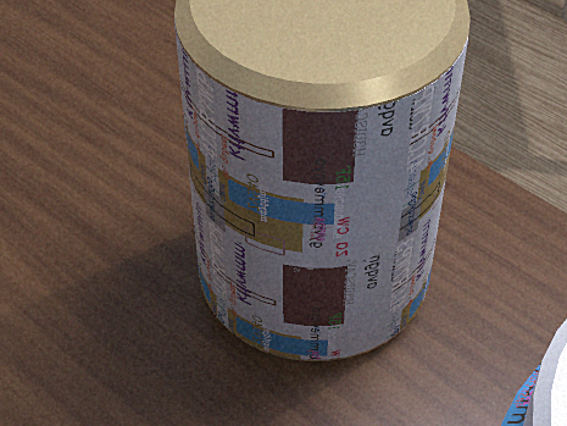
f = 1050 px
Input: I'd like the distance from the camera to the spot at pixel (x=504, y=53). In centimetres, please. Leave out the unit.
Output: 172.1
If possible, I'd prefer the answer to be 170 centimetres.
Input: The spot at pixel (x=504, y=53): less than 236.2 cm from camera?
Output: yes
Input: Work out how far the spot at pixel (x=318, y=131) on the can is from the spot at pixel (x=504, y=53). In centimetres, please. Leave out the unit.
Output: 154
